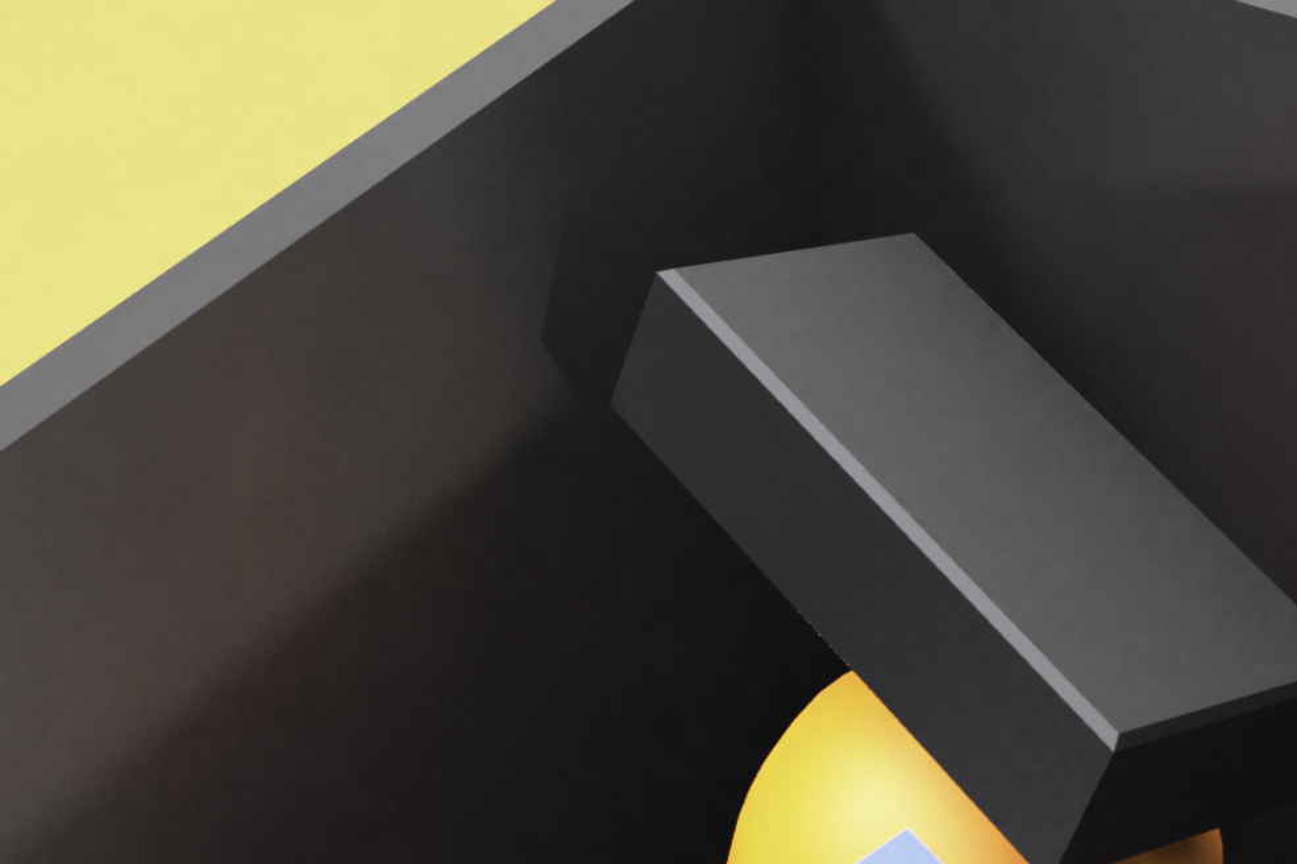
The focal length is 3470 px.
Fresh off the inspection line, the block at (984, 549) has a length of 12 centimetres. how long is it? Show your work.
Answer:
Actual span ≈ 12.0 cm (given)
No estimate is needed, so the answer is 12.0 cm.
